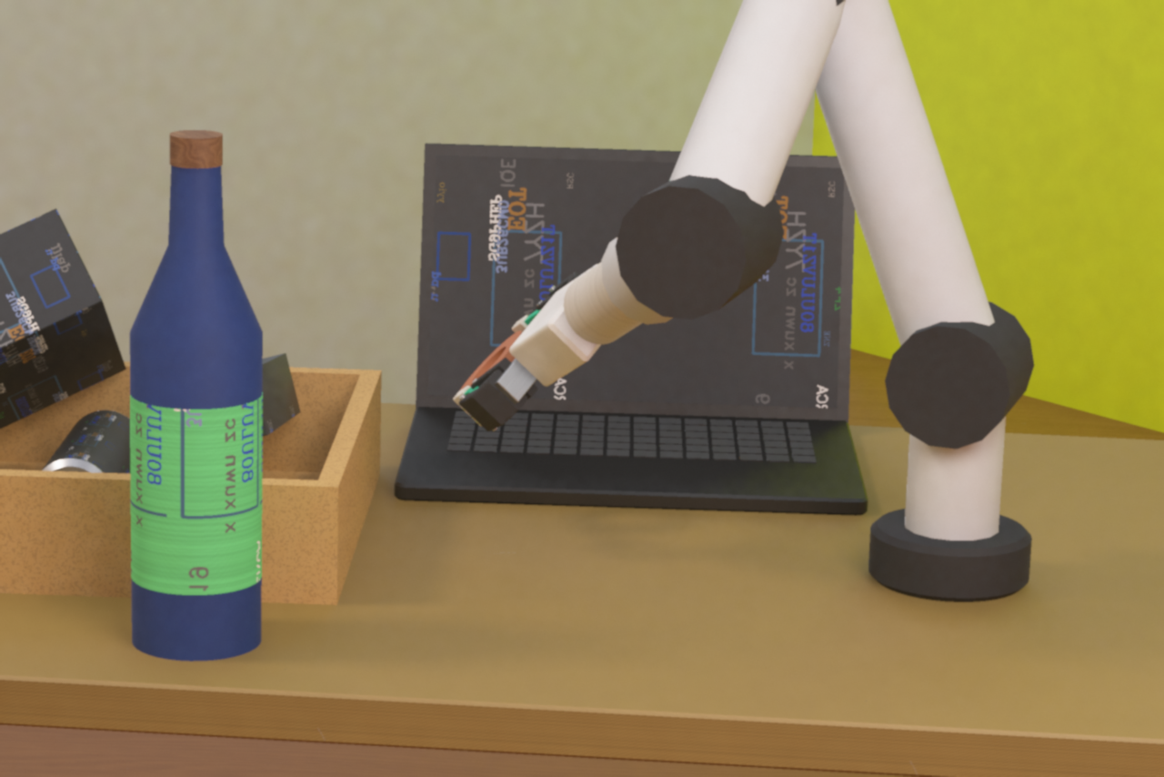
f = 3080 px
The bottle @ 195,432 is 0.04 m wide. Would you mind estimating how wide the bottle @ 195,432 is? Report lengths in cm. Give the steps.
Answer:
Actual span = 4.0 cm (your figure)
There's nothing to calculate: the width is 4.0 cm.
